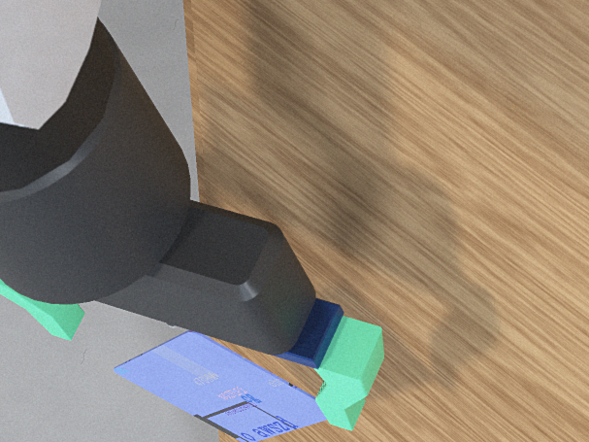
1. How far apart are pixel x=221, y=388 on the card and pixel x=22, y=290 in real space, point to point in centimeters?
Approx. 12.9 cm
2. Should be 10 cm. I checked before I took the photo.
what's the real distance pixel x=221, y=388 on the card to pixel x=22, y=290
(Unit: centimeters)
10 cm
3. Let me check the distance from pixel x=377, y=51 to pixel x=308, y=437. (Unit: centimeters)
Approx. 18 cm
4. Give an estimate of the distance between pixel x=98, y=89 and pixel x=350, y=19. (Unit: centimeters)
Approx. 9 cm
